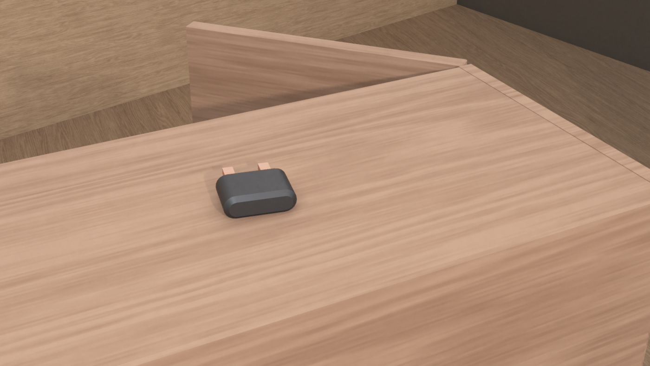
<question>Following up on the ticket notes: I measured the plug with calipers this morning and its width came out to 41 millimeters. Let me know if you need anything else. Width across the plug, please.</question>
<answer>41 millimeters</answer>
